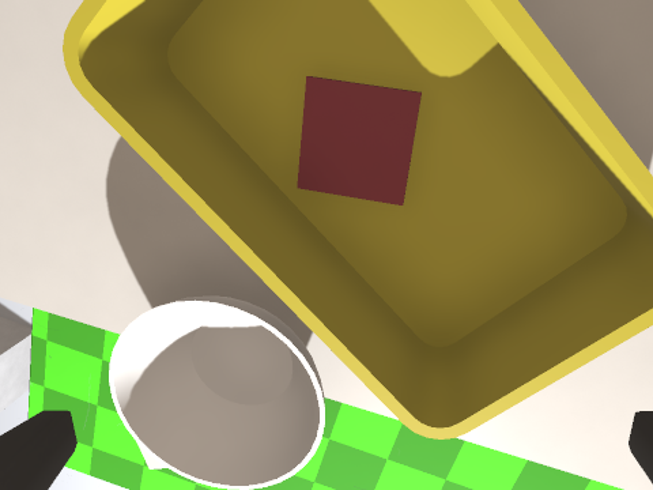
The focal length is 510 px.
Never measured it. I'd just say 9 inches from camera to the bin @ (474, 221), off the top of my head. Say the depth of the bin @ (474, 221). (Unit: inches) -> 10
